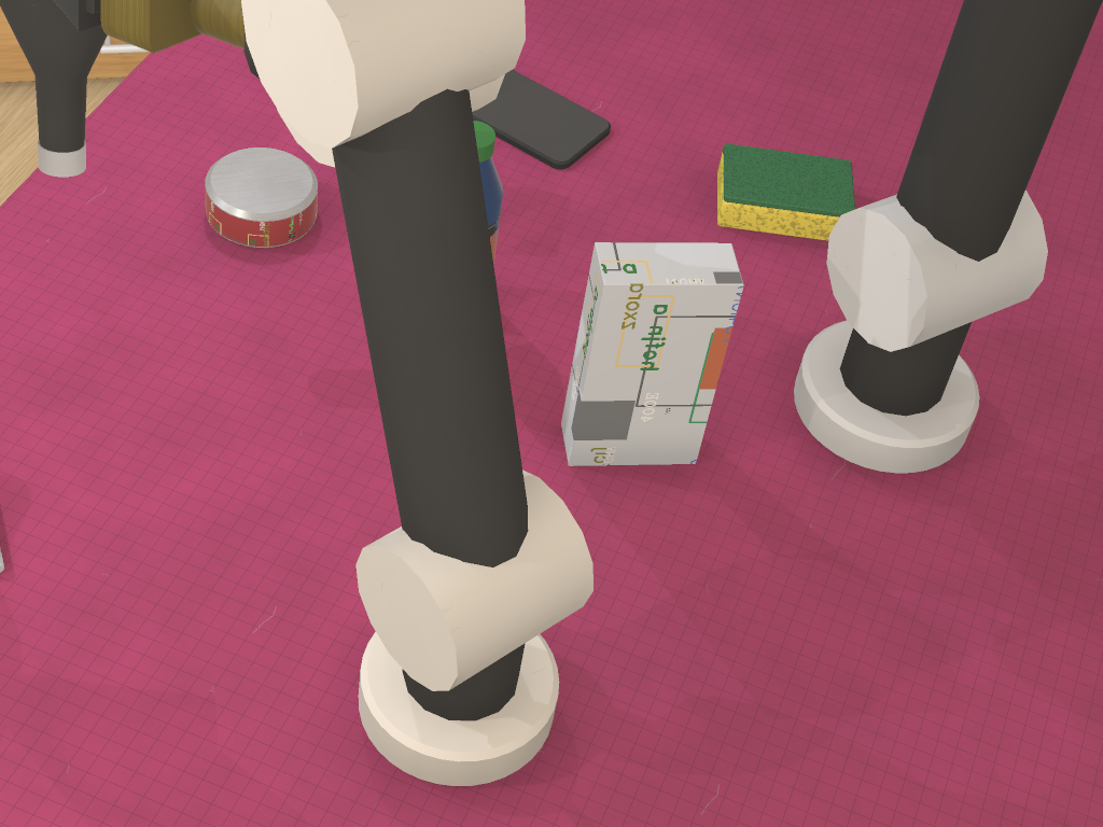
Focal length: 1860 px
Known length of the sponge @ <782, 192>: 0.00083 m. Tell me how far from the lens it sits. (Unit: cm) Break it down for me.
0.00083 m can't be right, so I'll go by the picture.
Physical size ≈ 11.1 cm
Endpoints: (718, 184), (855, 202)
Apparent size = √((855 − 718)² + (202 − 184)²) = 138 px
Distance = focal length × physical size ÷ apparent size = 1860 × 11.1 ÷ 138 = 149.6 cm
